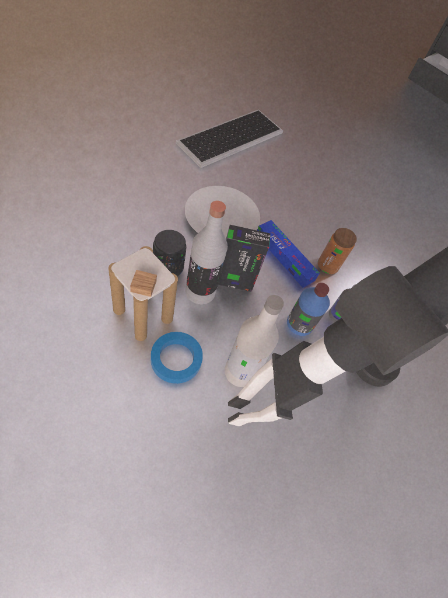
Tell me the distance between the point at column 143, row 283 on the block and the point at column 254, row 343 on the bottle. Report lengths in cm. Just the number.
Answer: 24.5
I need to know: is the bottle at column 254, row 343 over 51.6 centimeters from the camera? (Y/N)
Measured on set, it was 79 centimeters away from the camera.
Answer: Y
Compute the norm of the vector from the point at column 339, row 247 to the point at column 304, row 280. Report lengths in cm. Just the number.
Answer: 11.9
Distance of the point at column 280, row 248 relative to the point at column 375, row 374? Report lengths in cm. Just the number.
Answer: 40
